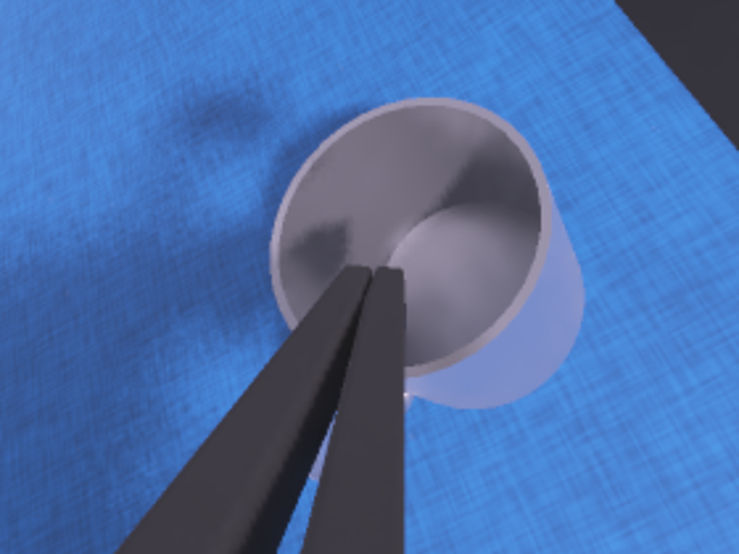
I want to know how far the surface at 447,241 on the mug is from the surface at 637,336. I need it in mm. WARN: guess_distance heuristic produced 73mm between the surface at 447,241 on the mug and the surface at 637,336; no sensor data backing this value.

about 87mm

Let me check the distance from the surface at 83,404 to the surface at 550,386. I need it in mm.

about 229mm

